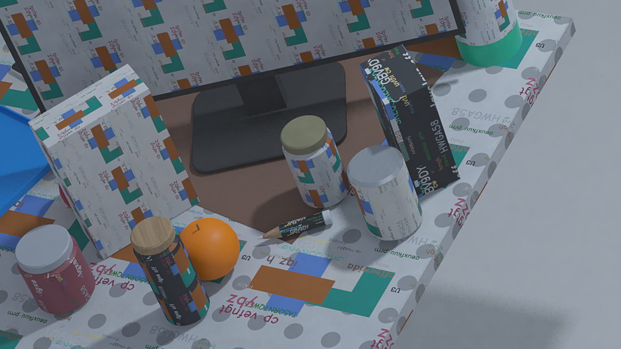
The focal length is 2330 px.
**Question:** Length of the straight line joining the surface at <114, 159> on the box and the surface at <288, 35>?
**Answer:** As the crow flies, the surface at <114, 159> on the box to the surface at <288, 35> is 29cm.

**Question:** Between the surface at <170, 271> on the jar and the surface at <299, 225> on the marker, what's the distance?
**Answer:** The distance from the surface at <170, 271> on the jar to the surface at <299, 225> on the marker is 21cm.

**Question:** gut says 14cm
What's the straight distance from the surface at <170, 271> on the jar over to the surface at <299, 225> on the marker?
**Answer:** The surface at <170, 271> on the jar and the surface at <299, 225> on the marker are 21cm apart.

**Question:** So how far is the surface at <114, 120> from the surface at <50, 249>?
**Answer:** Measured in 3D, the distance from the surface at <114, 120> to the surface at <50, 249> is 19cm.

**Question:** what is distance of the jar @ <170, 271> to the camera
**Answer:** The jar @ <170, 271> is at a depth of 291cm.

